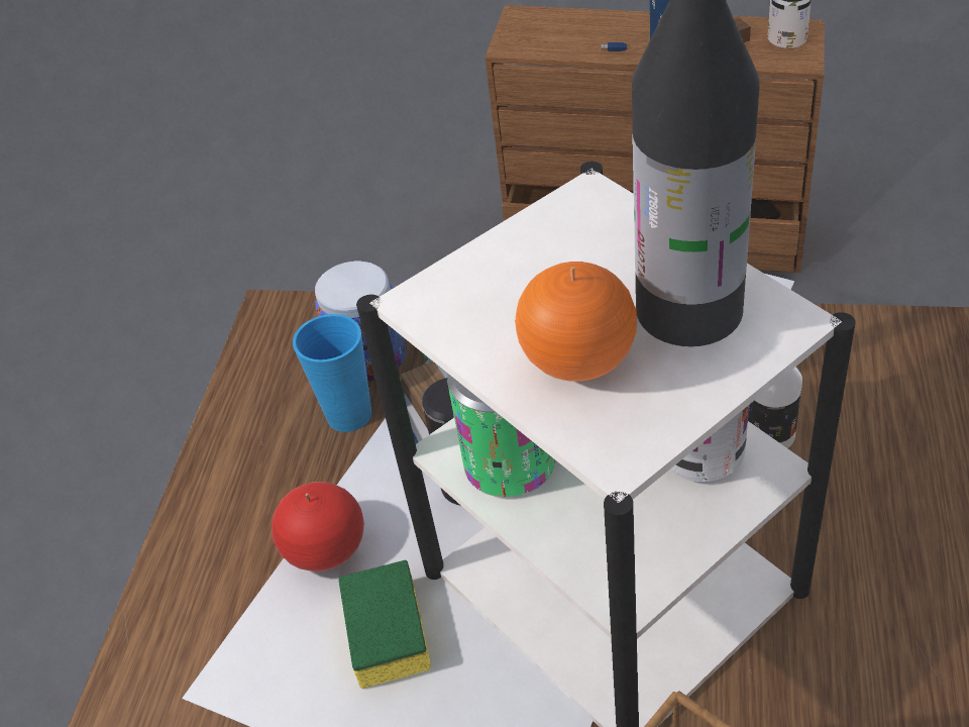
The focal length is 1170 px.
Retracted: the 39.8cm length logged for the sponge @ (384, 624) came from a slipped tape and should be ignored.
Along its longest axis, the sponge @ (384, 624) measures 10cm.
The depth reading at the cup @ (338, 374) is 113.3cm.
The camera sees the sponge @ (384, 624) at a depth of 100.4cm.
